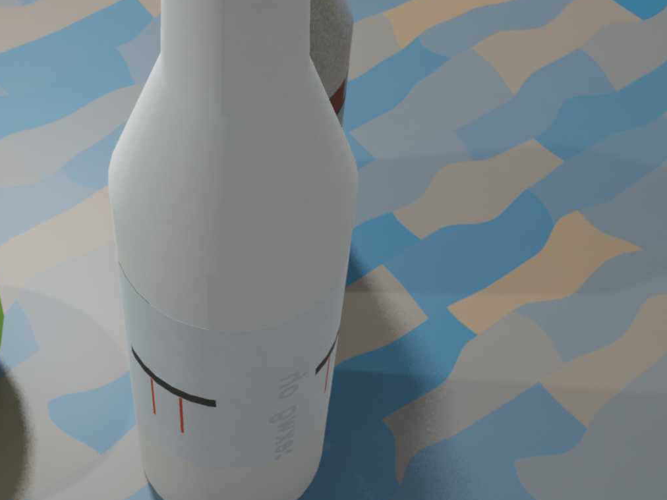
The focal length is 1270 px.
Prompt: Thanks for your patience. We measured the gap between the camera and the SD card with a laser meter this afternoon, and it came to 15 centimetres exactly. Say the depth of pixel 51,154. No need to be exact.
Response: Relative to the camera, pixel 51,154 sits at a depth of 48 centimetres.

